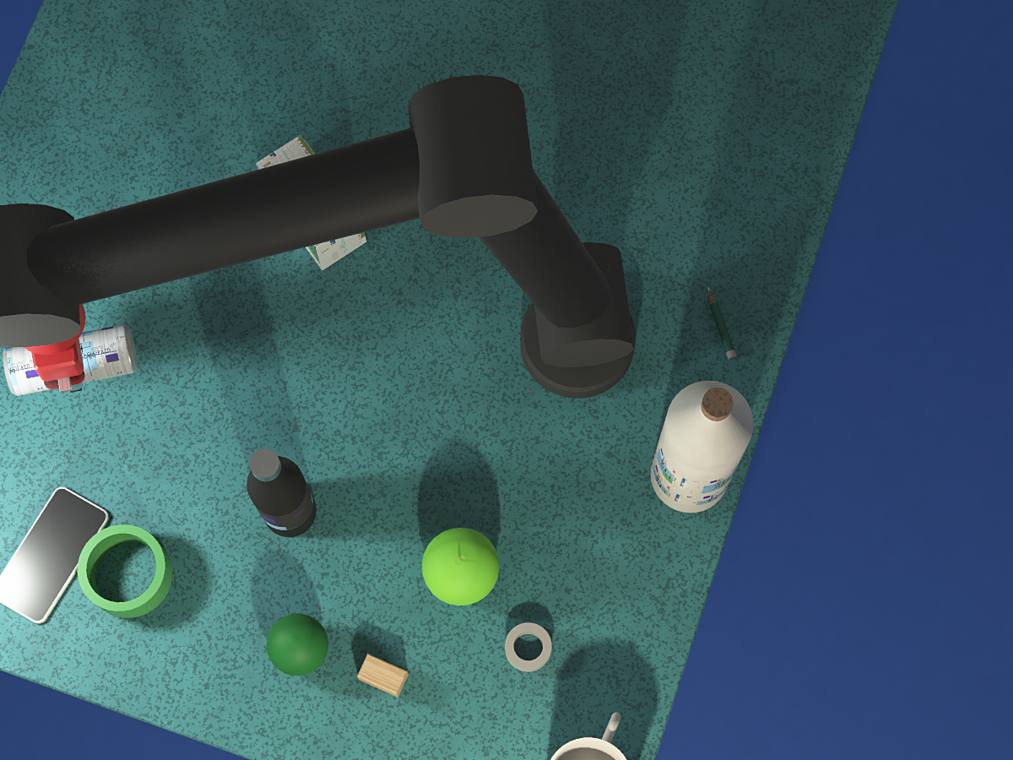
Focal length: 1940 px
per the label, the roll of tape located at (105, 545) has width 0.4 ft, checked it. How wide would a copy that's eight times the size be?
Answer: Going by the figure you gave, it's 3.2 ft.
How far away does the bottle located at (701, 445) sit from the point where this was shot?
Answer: Depth: 7.5 ft.
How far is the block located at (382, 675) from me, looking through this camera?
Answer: 8.1 ft.
